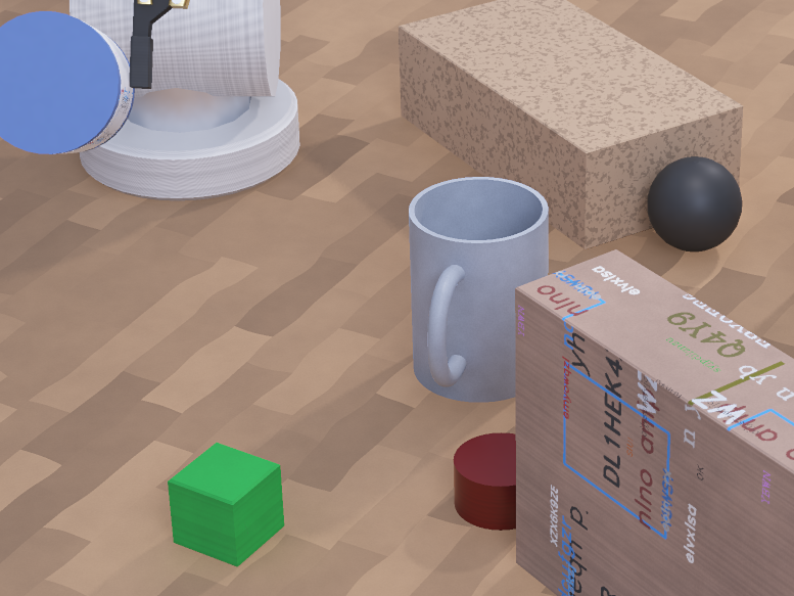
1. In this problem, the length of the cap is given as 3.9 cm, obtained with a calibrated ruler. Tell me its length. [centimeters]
It's 3.9 cm long.
